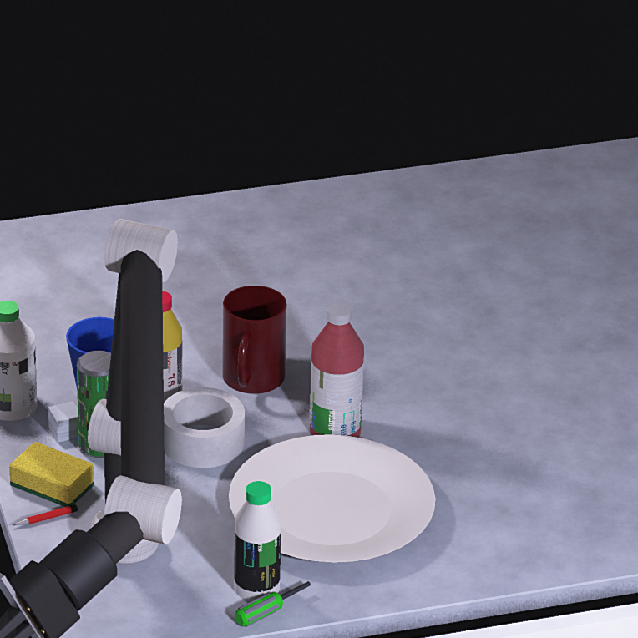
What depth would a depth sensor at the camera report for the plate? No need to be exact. 4 m
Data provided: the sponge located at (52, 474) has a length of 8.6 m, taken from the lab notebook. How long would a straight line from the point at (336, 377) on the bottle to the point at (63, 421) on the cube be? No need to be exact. 0.4 m
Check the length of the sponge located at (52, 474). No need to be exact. 8.6 m can't be right. It looks like about 0.1 m.
